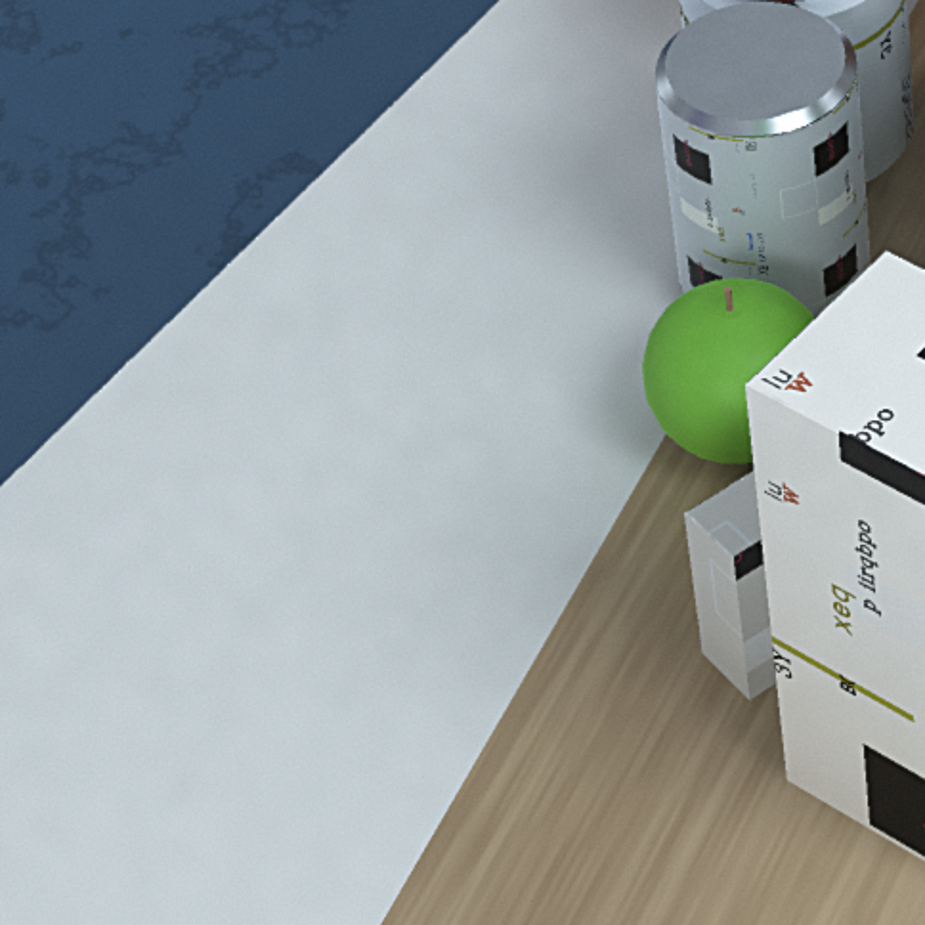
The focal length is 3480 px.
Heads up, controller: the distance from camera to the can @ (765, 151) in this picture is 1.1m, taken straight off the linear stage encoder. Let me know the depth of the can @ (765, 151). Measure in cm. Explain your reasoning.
Depth = 110.0 cm (from the question)
There's nothing to calculate: the depth is 110.0 cm.
